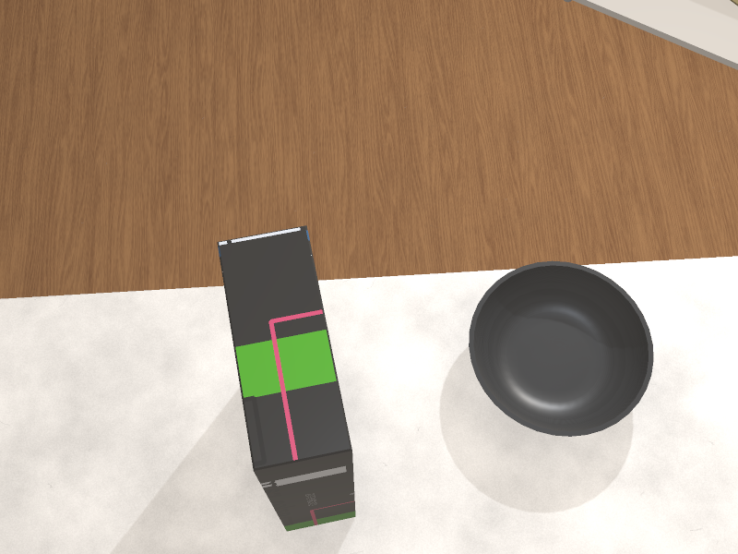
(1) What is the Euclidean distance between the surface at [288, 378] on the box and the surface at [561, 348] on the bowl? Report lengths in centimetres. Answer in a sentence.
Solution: I get 24.3 cm.
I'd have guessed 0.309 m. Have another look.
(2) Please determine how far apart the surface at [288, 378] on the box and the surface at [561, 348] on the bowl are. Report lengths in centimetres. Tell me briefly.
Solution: Straight line: 24.3 cm.
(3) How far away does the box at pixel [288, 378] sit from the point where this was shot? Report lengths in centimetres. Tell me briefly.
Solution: About 38.4 cm.
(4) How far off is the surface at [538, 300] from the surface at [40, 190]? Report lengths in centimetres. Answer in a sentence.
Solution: That's roughly 119.2 cm.
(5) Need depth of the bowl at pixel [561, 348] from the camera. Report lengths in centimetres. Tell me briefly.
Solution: 57.2 cm or so.
